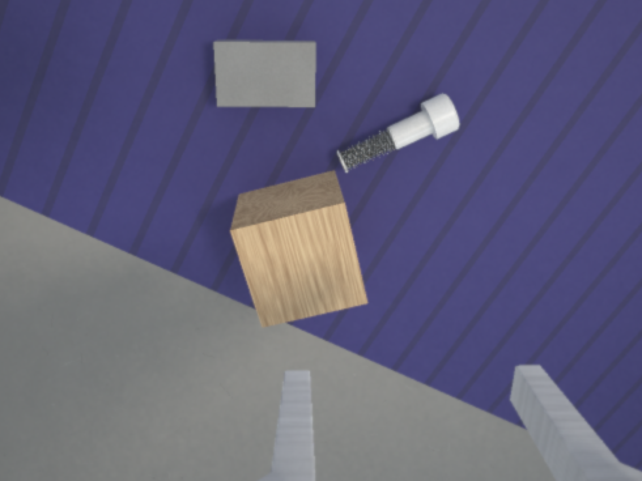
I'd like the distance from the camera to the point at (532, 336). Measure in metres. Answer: Looks like 0.275 metres.
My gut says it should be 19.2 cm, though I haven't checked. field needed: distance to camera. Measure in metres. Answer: I'd say 0.275 metres.
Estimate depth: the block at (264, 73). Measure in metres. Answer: Depth: 0.205 metres.
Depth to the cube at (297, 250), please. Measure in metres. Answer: About 0.202 metres from the camera.
